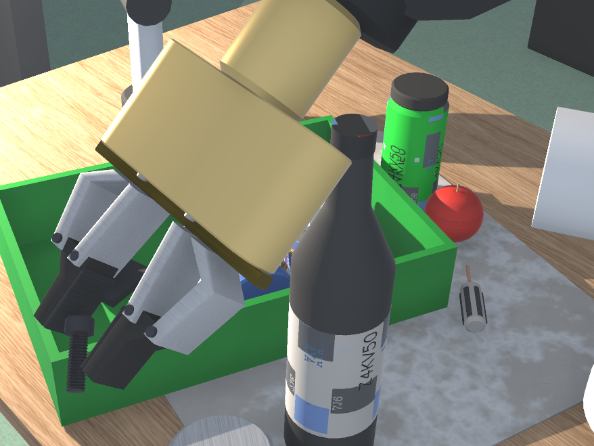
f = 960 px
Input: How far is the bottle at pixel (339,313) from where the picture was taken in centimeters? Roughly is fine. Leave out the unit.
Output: 67
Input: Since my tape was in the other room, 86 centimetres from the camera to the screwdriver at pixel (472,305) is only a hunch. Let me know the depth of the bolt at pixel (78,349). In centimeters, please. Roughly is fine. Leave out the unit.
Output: 40
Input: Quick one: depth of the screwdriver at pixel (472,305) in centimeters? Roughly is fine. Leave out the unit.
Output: 91
